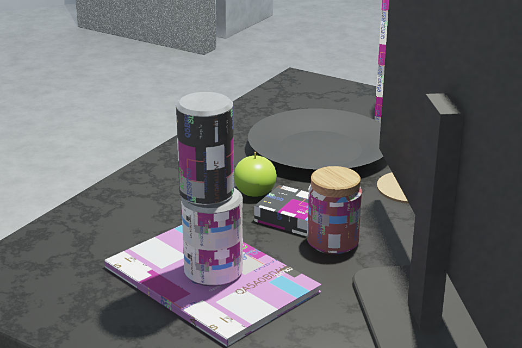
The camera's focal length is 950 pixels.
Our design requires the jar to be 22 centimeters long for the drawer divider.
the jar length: 11.5 centimeters
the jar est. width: 6.8 centimeters
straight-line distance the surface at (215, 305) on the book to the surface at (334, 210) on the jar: 20.5 centimeters
